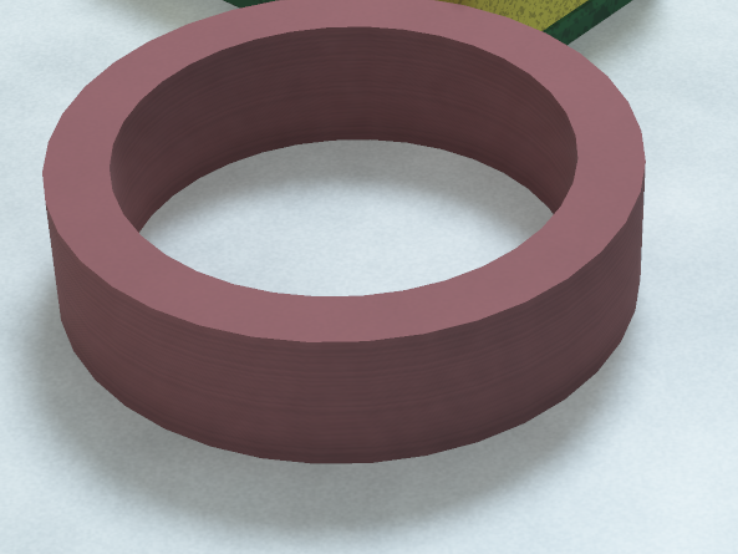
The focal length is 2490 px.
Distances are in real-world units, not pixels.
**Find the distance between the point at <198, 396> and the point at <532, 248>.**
About 56 mm.

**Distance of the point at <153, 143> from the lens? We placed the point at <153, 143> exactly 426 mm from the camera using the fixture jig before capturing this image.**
426 mm.

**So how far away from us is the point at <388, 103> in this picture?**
About 443 mm.

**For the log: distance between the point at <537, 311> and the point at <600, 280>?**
About 15 mm.

